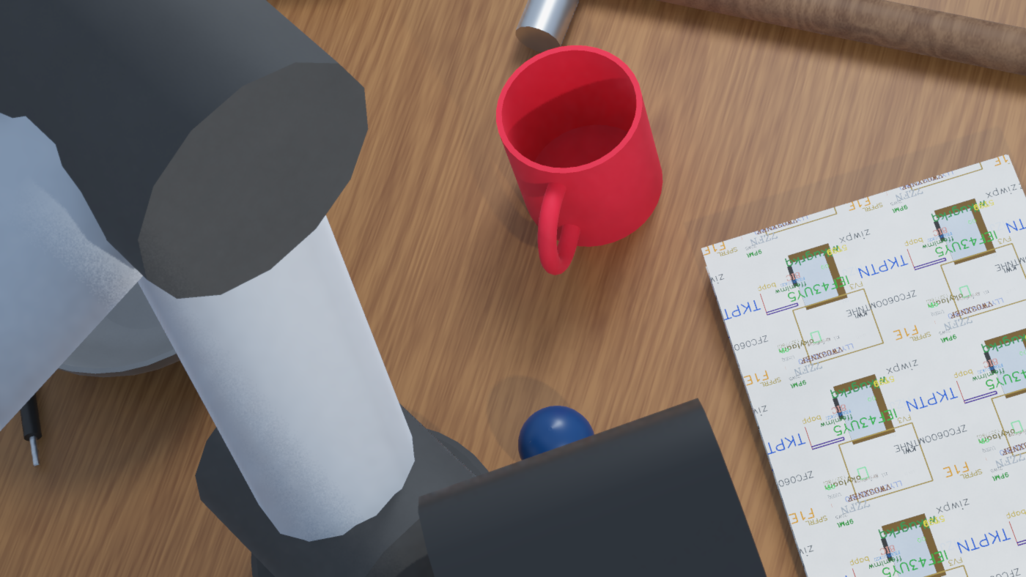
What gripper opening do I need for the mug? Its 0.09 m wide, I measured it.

0.09 m

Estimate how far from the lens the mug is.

1.62 m

